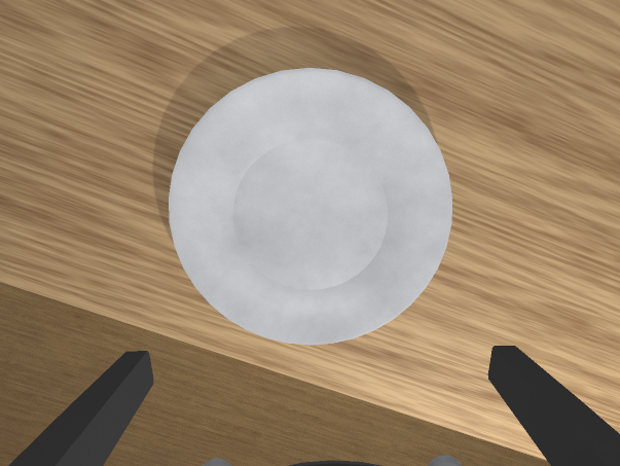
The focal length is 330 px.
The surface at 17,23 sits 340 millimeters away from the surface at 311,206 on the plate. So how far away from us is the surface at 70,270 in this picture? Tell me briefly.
Depth: 397 millimeters.

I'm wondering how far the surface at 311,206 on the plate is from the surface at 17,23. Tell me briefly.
Based on your figure, 340 millimeters.

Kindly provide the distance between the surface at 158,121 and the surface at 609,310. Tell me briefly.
574 millimeters

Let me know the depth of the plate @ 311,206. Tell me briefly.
That's 366 millimeters.

